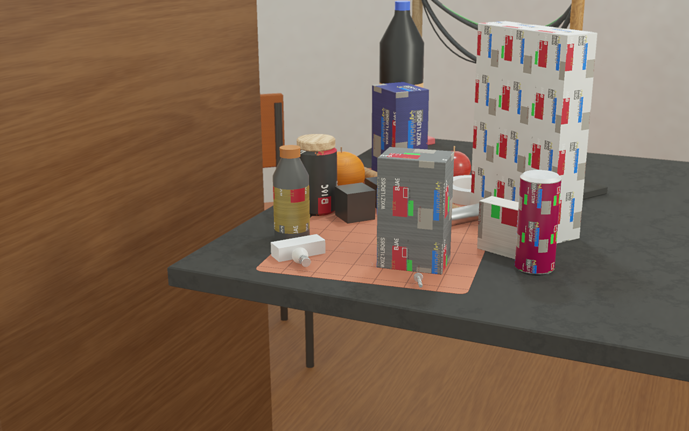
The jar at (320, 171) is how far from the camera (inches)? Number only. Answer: 52.9
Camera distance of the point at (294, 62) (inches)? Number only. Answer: 153.8
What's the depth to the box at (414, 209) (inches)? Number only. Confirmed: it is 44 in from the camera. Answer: 44
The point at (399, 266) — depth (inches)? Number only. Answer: 45.2
